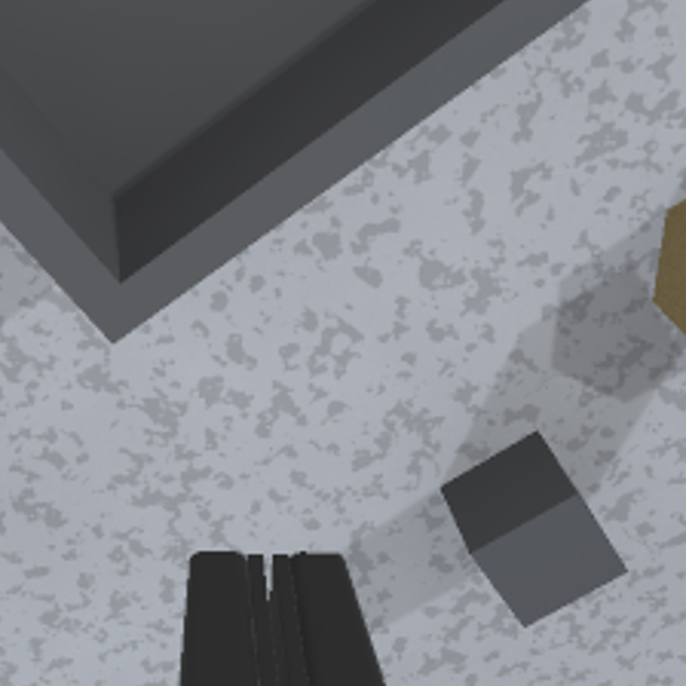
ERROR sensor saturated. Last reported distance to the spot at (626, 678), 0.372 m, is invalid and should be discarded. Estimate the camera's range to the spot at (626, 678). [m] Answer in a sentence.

The depth at the spot at (626, 678) is 0.288 m.

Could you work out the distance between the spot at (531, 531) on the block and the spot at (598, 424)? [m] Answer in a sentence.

Measured point to point, the spot at (531, 531) on the block and the spot at (598, 424) are 0.032 m apart.

